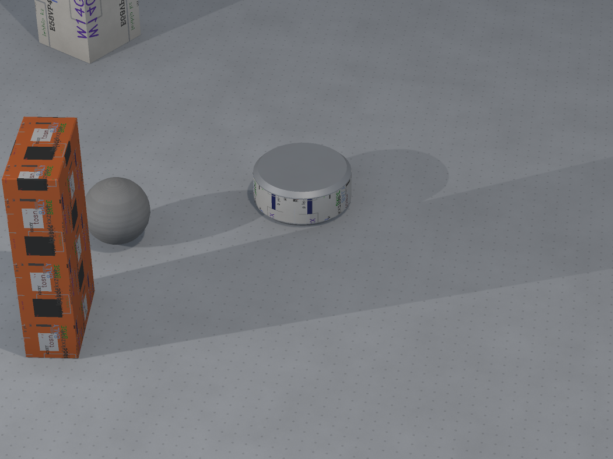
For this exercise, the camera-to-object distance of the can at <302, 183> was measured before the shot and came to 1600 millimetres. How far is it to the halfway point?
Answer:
800 millimetres
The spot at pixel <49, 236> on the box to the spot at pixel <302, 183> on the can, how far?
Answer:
approximately 316 millimetres
